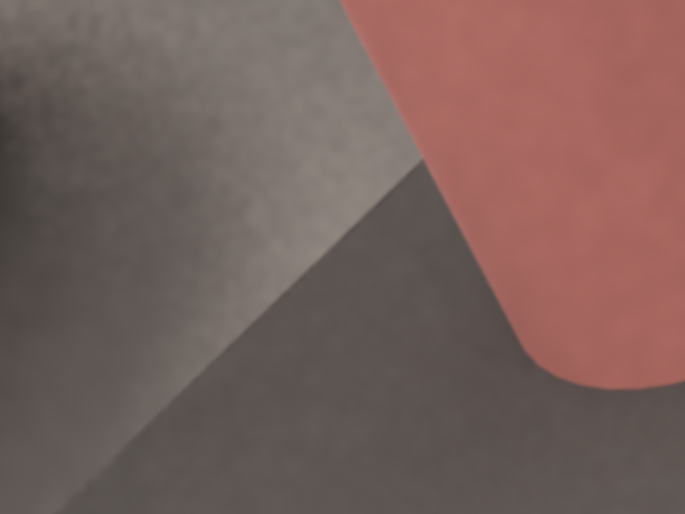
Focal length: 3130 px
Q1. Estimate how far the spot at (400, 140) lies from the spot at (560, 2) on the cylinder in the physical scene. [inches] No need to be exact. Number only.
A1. 4

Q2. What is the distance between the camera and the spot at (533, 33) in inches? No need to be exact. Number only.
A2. 13

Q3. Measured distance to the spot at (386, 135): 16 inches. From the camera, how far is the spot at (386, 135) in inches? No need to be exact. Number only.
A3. 16

